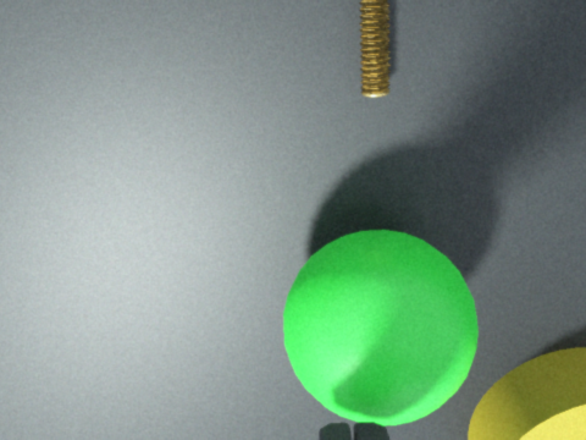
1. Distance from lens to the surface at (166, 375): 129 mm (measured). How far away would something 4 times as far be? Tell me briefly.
It works out to 516 mm.
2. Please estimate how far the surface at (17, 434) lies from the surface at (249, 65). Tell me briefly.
As the crow flies, the surface at (17, 434) to the surface at (249, 65) is 96 mm.
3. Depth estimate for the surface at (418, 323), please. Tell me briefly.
Seen from the camera, the surface at (418, 323) lies at a depth of 90 mm.
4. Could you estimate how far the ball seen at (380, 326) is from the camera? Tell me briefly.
The depth of the ball seen at (380, 326) is 90 mm.
